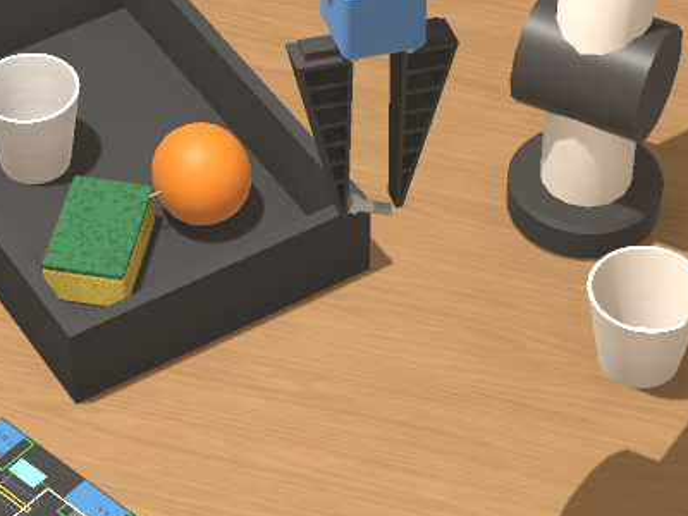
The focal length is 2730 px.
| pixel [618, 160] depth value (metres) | 2.1 |
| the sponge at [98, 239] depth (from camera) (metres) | 2.1 |
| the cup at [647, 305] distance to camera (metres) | 2.1 |
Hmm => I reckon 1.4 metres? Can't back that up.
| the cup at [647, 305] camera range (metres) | 2.1 |
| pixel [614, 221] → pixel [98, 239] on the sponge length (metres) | 0.4 |
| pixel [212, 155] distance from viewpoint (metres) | 2.1 |
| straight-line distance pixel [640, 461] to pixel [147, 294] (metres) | 0.4 |
